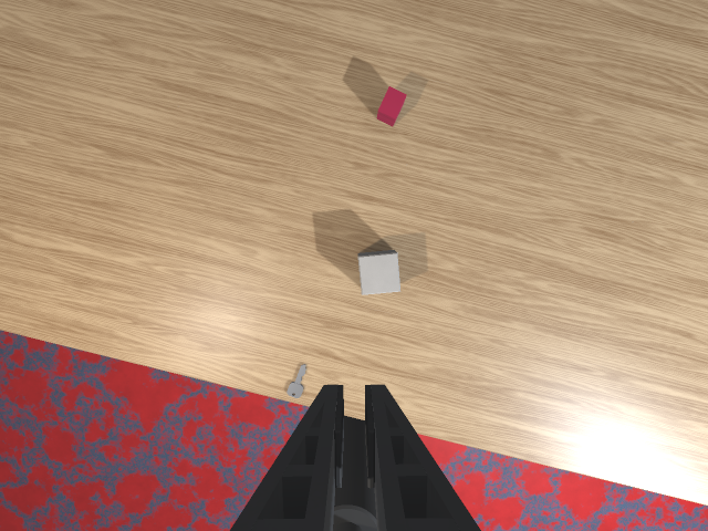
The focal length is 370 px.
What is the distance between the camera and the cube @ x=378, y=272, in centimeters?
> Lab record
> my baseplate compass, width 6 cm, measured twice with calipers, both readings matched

I'd say 41.3 cm.

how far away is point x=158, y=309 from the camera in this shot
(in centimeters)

46.9 cm or so.

